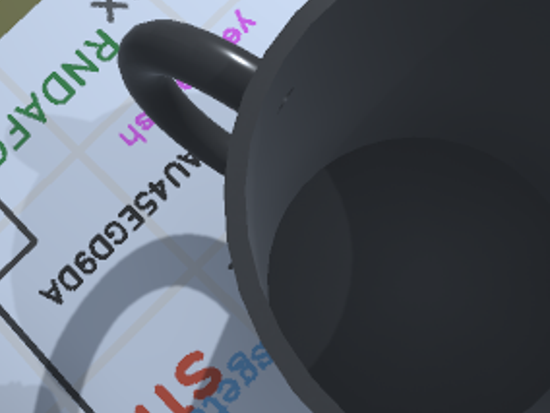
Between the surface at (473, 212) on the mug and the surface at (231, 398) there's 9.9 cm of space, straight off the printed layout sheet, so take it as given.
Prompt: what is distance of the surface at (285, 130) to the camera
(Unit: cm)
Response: Roughly 15.8 centimeters

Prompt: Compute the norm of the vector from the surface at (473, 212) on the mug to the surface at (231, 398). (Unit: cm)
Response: 9.9 centimeters

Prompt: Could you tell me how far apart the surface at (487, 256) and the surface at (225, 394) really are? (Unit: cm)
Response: Roughly 9.5 centimeters

